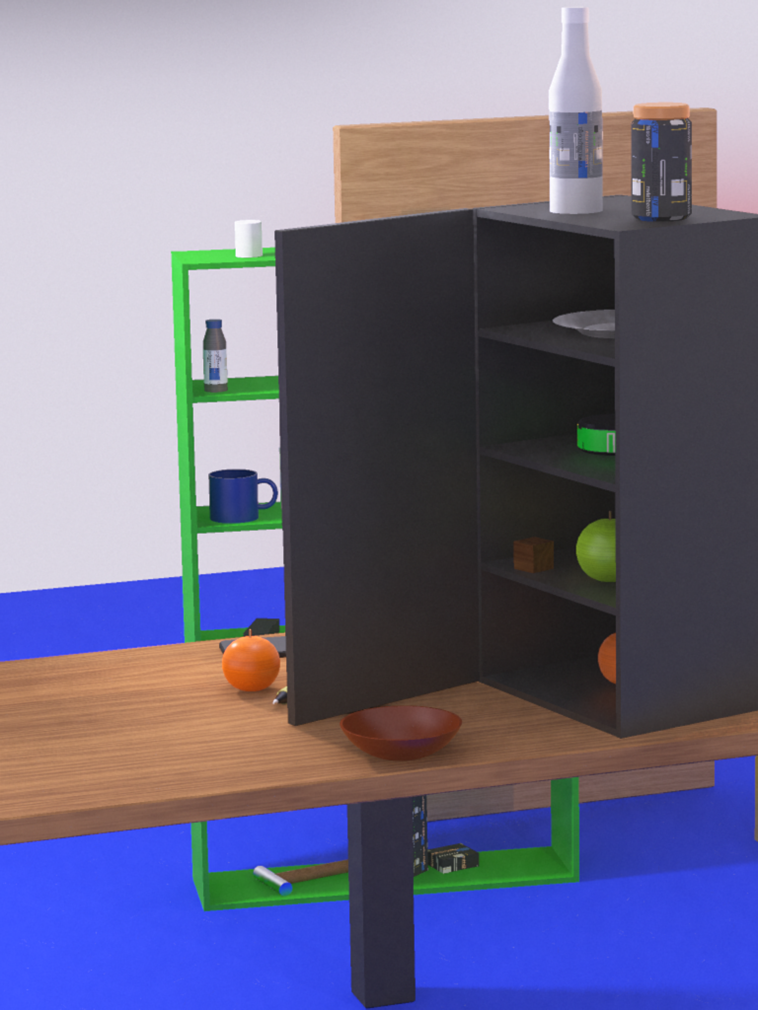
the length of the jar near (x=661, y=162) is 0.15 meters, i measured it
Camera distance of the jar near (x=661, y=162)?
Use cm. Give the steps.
Real size ~ 15.0 cm (your figure)
Endpoints: (661, 103), (661, 221)
Apparent size = 221 - 103 = 118 px
Focal length ~ 2980 px
Depth = focal length * real size / apparent size = 2980 * 15.0 / 118 = 378.8 cm
